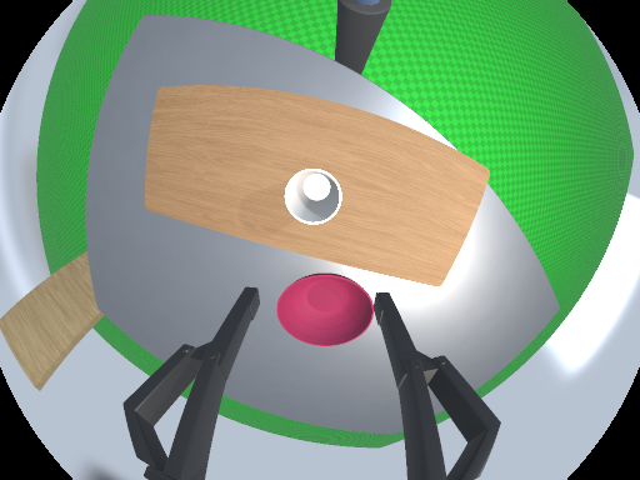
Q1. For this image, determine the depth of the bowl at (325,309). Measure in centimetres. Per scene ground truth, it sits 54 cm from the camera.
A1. I'll go with the given 54 cm.

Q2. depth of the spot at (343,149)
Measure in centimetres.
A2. Depth: 39.4 cm.

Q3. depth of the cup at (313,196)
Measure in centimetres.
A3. The camera is 42.9 cm from the cup at (313,196).

